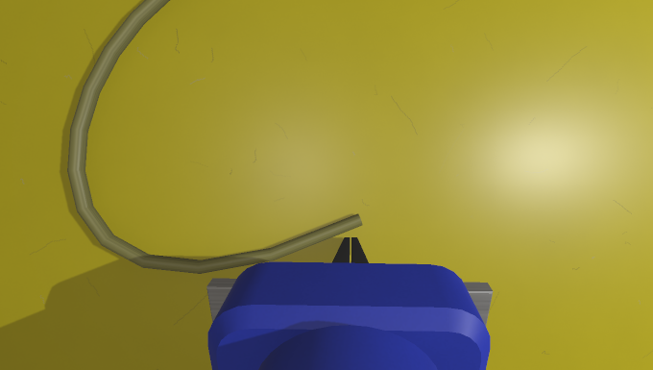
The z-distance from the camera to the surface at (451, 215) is 172 millimetres.
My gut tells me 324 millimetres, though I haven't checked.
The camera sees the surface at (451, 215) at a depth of 172 millimetres.
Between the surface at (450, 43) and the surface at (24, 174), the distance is 222 millimetres.
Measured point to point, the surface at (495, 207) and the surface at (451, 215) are 26 millimetres apart.
